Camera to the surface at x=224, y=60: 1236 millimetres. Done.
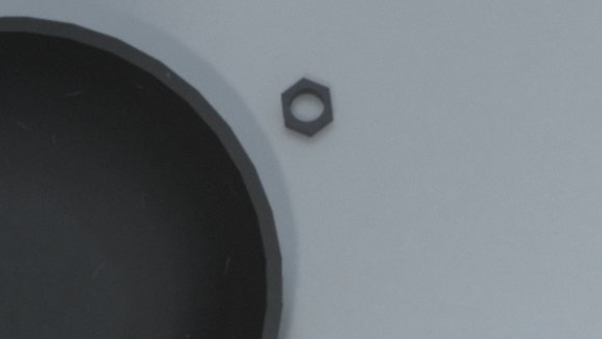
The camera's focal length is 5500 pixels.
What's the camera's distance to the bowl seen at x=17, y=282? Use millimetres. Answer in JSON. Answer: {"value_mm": 1220}
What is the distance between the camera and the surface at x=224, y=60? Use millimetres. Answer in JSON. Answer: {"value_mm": 1236}
